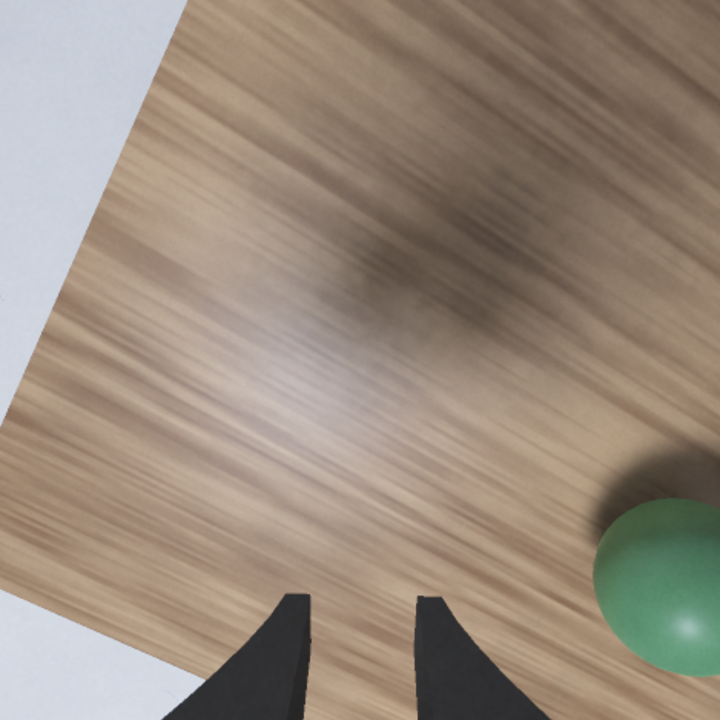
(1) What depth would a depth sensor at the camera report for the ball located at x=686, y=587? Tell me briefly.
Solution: In camera coordinates, the ball located at x=686, y=587 has a depth of 19 cm.
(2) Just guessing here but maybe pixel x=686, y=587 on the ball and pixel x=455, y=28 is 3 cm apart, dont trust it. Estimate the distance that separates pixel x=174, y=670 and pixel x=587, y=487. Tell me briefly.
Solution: The vector from pixel x=174, y=670 to pixel x=587, y=487 has a length of 20 cm.
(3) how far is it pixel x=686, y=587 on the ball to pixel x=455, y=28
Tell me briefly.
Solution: Pixel x=686, y=587 on the ball and pixel x=455, y=28 are 19 cm apart.
